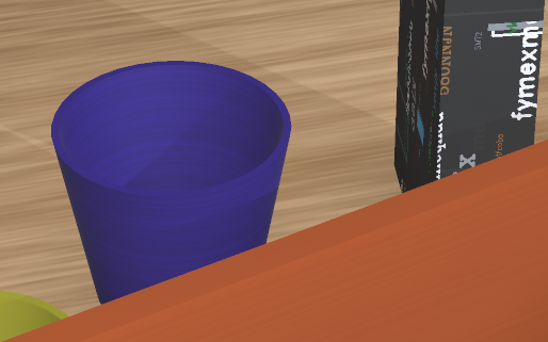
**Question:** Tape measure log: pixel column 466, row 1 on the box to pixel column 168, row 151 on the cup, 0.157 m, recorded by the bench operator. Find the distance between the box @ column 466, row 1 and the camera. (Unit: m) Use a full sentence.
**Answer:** The box @ column 466, row 1 has a depth from the camera of 0.836 m.

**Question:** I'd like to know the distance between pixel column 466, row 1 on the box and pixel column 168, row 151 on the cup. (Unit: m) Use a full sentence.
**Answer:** Measured in 3D, the distance from pixel column 466, row 1 on the box to pixel column 168, row 151 on the cup is 0.157 m.

